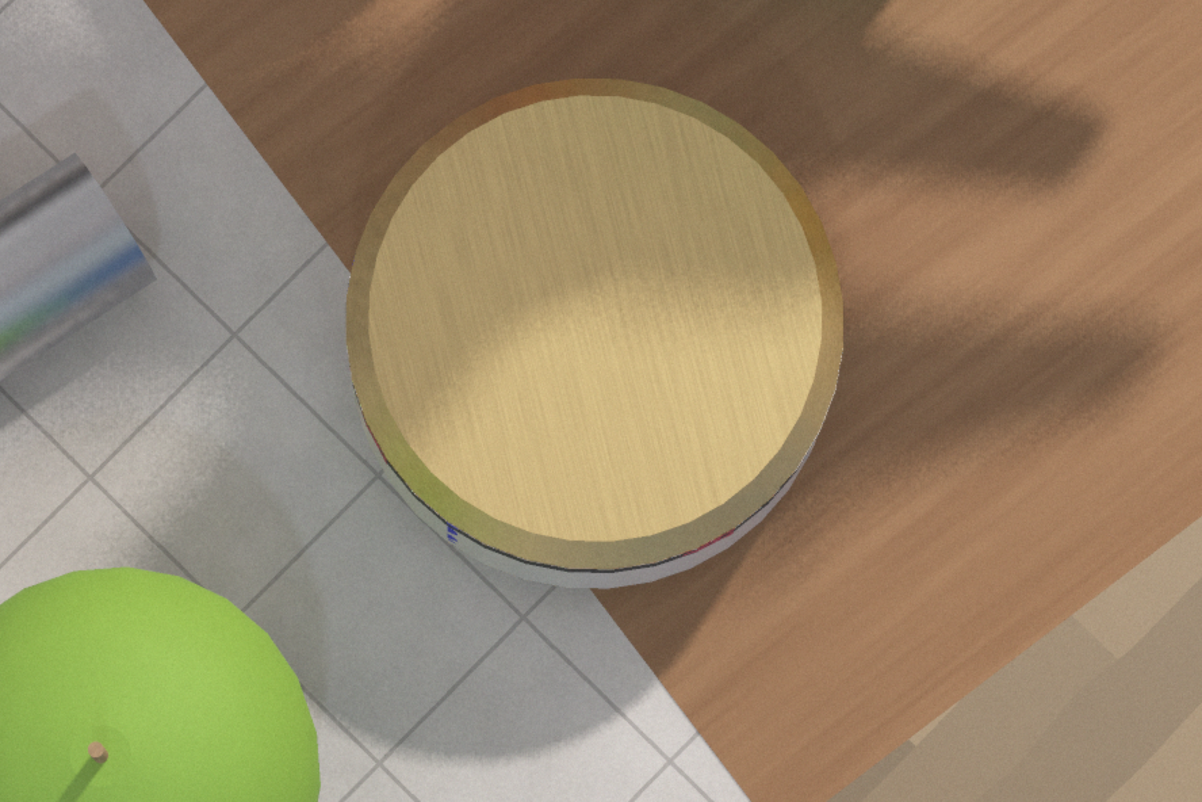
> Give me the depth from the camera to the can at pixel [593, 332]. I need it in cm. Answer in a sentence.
The range from the camera to the can at pixel [593, 332] is 80.4 cm.
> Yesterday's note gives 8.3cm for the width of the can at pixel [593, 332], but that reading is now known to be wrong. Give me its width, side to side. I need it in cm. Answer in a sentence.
Measured across, the can at pixel [593, 332] comes to 8.4 cm.
